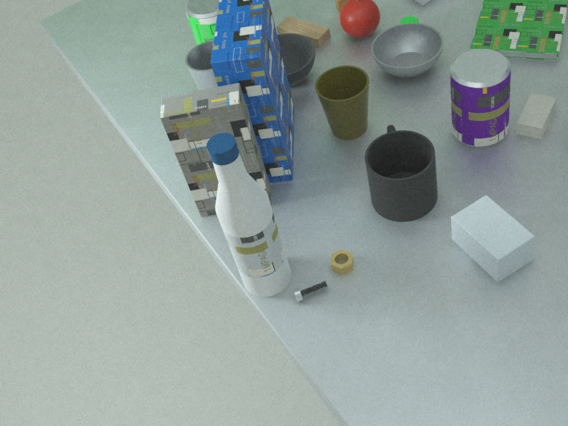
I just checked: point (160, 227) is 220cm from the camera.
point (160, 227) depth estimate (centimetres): 220
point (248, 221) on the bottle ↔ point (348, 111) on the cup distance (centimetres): 28
